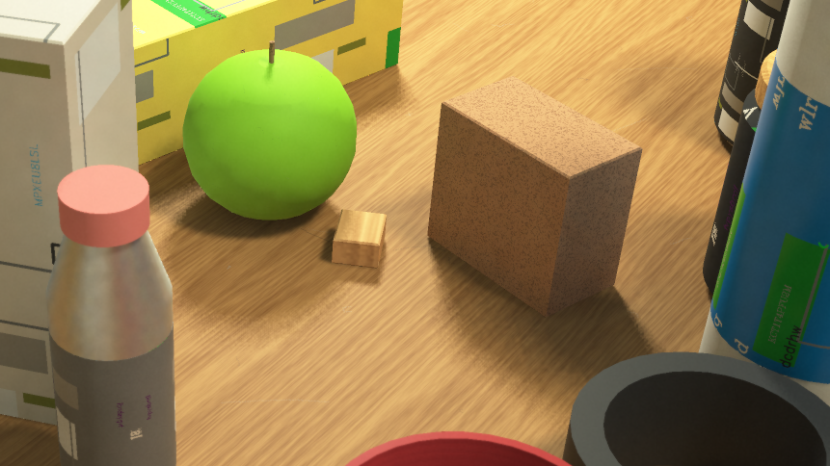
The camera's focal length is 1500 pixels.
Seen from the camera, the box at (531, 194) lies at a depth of 637 millimeters.
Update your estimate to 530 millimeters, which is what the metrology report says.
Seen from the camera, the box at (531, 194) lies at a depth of 530 millimeters.
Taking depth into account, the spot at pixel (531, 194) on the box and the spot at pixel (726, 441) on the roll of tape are 114 millimeters apart.
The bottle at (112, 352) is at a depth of 421 millimeters.
